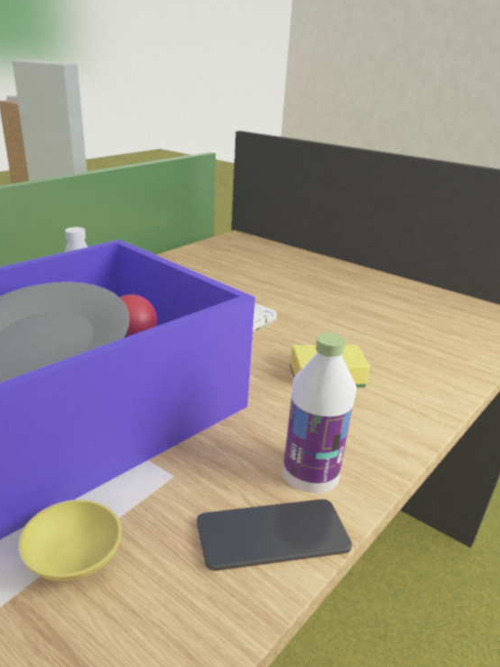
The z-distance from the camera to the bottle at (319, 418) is 58.8 cm.
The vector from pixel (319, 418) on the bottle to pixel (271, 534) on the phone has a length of 13.2 cm.
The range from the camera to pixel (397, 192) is 123.7 cm.
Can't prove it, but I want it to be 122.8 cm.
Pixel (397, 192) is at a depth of 123.7 cm.
